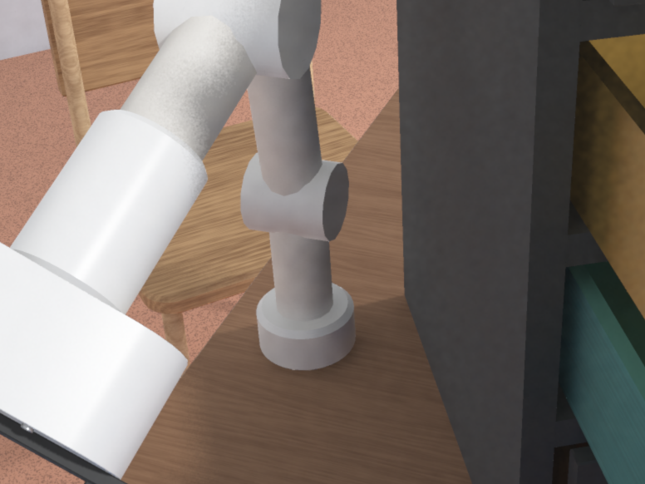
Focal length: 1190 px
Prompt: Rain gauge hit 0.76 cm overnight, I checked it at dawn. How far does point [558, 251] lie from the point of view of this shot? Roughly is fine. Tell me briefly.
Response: Depth: 52 cm.

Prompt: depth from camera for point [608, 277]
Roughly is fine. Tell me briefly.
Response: Roughly 67 cm.

